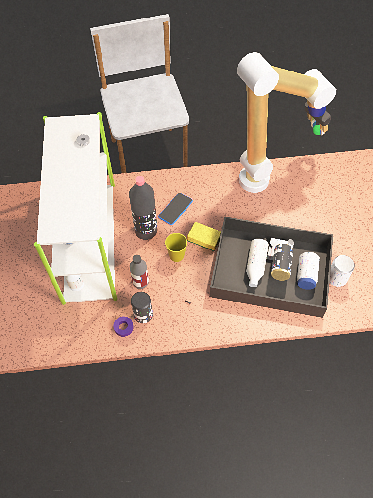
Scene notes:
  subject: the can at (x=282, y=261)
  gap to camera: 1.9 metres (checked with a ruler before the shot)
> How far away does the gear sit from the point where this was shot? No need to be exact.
1.8 metres
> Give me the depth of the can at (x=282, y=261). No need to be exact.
1.9 metres
